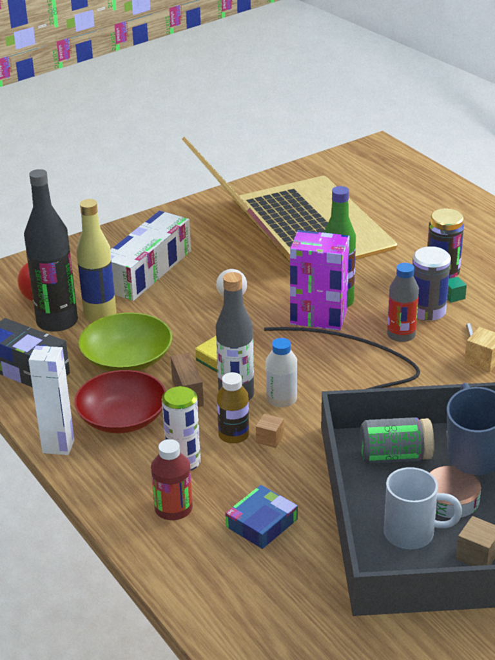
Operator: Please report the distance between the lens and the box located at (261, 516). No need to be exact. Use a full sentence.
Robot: The range from the camera to the box located at (261, 516) is 1.8 metres.
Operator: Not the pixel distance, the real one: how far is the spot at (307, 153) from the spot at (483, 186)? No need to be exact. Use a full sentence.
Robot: The straight-line distance between the spot at (307, 153) and the spot at (483, 186) is 0.6 metres.
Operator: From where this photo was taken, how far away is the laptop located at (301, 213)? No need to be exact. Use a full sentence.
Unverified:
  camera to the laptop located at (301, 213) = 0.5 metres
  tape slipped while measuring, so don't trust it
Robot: The laptop located at (301, 213) is at a depth of 2.6 metres.
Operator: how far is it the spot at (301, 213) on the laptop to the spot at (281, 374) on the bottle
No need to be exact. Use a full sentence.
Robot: Between the spot at (301, 213) on the laptop and the spot at (281, 374) on the bottle, the distance is 0.6 metres.
